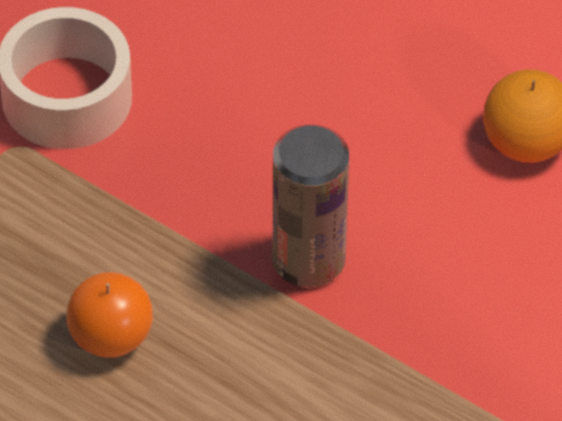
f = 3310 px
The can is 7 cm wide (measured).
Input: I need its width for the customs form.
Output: 7 cm
